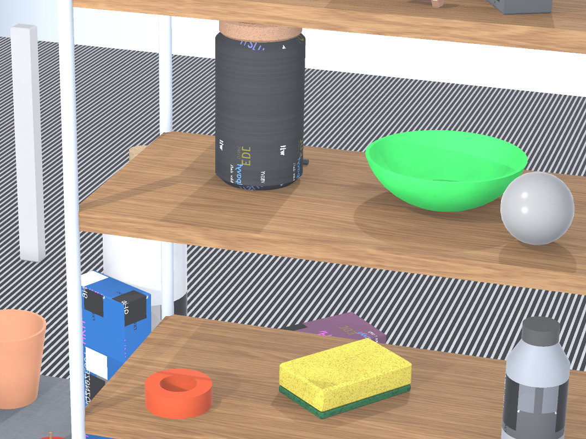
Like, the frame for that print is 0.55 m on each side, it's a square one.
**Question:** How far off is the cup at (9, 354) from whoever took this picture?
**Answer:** About 1.8 m

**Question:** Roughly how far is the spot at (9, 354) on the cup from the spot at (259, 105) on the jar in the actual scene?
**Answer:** About 0.6 m

